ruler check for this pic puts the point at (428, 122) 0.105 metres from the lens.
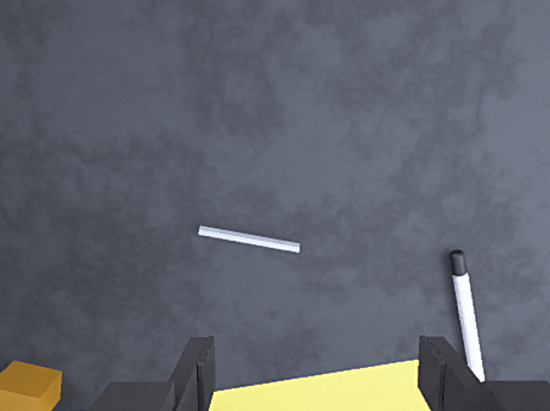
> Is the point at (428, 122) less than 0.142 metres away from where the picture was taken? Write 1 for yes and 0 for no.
1
